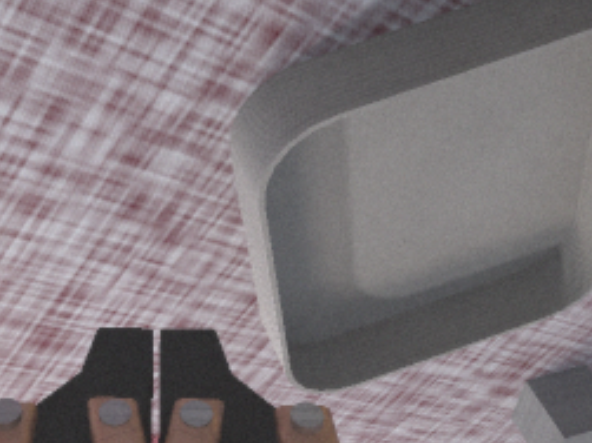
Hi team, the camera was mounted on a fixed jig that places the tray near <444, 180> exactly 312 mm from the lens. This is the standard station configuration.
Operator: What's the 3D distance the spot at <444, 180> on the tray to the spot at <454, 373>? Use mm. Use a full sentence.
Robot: A string stretched from the spot at <444, 180> on the tray to the spot at <454, 373> would measure 126 mm.
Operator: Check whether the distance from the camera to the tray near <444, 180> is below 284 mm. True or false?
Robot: False
